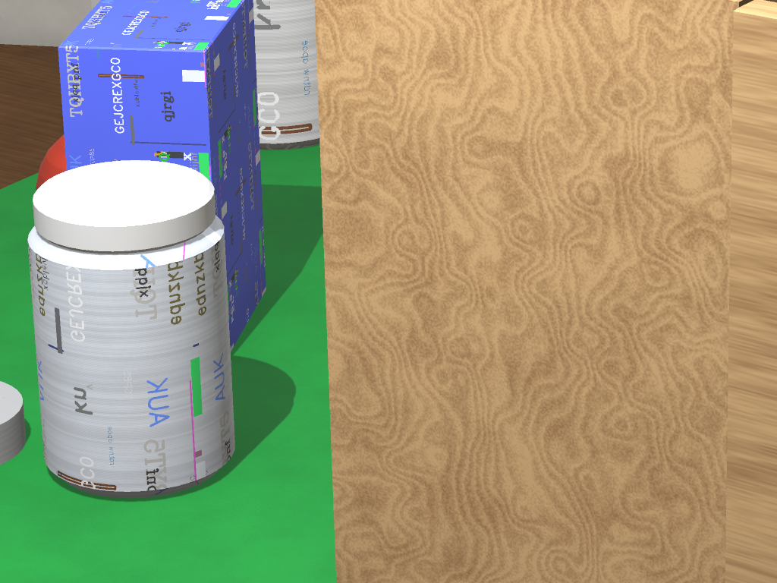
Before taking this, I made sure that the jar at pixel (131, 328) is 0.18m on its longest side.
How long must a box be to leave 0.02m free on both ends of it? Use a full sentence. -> Going by the figure you gave, it's 0.22m.
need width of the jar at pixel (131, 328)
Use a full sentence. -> The true width of the jar at pixel (131, 328) is 0.1m.
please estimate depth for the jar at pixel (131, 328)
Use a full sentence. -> The jar at pixel (131, 328) sits 1.63m from the camera.
